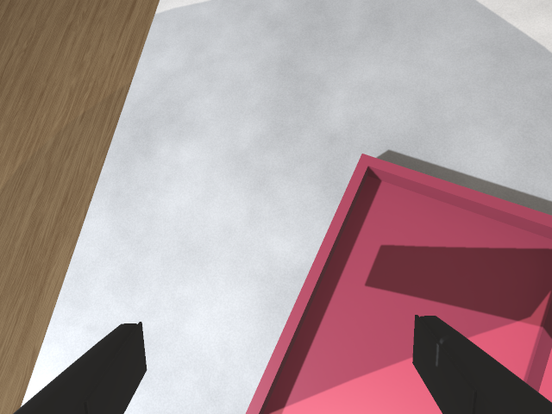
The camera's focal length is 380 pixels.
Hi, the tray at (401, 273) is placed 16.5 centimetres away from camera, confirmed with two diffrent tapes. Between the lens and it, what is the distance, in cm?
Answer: 16.5
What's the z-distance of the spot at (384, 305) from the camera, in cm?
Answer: 16.2
